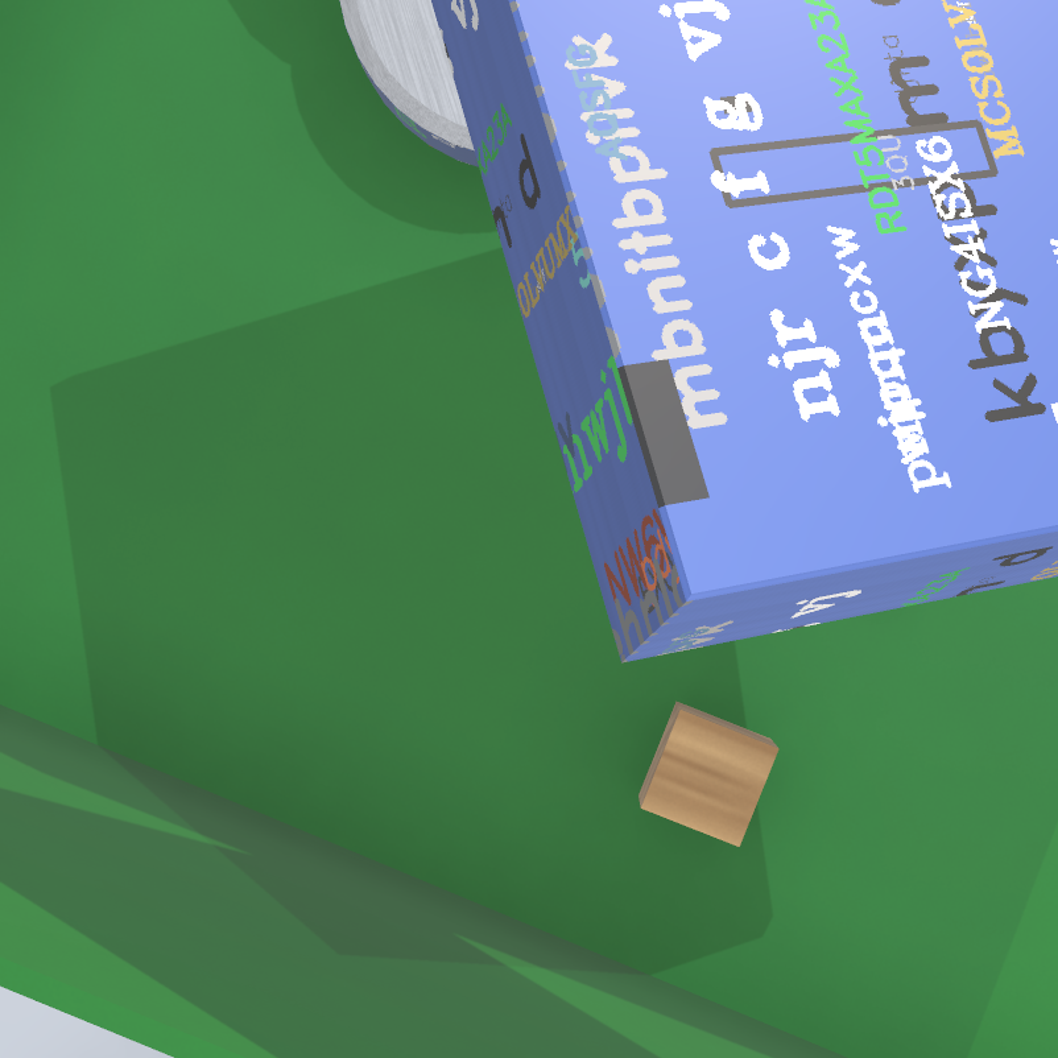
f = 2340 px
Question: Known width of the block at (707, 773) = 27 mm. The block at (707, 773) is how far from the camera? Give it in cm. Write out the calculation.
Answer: Real size = 2.7 cm (given)
Endpoints: (656, 753), (760, 795)
Size in the image = √((760 − 656)² + (795 − 753)²) = 112 px
Distance from the camera = focal length × real size ÷ size in the image = 2340 × 2.7 ÷ 112 = 56.4 cm
